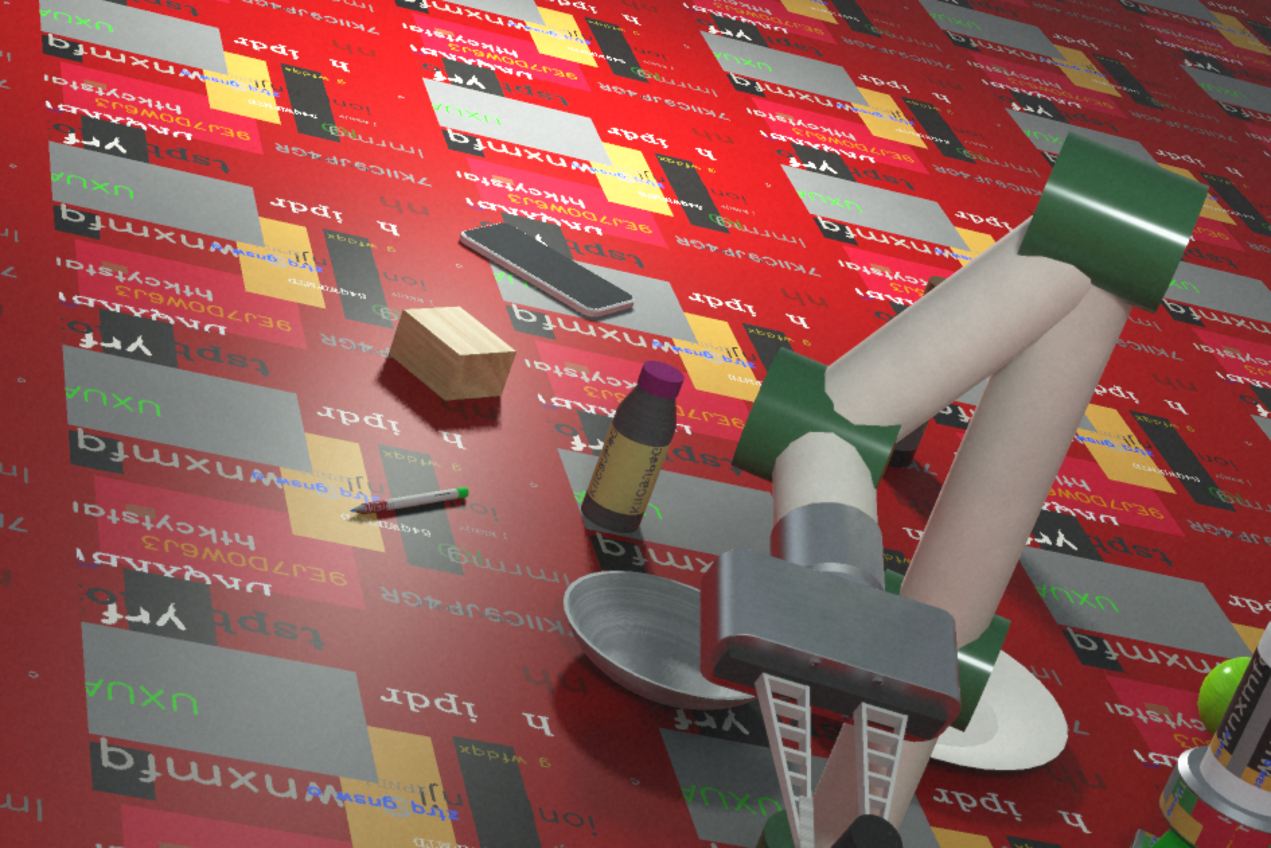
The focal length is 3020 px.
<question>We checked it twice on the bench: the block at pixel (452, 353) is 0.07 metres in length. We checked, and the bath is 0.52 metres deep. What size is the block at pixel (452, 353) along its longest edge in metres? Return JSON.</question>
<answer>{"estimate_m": 0.07}</answer>
